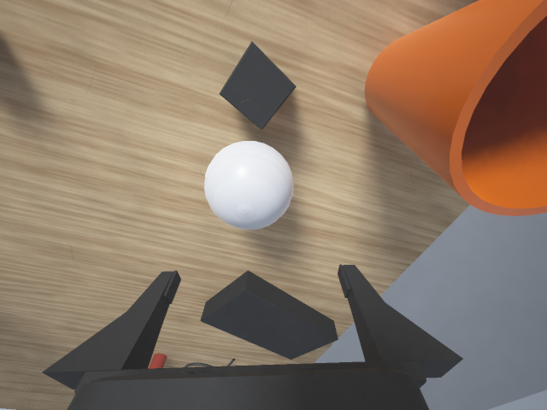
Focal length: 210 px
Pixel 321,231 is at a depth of 20 cm.
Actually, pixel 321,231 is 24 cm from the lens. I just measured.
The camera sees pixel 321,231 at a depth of 24 cm.
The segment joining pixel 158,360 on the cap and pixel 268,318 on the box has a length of 29 cm.
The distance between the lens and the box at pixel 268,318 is 29 cm.
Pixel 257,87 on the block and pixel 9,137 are 23 cm apart.
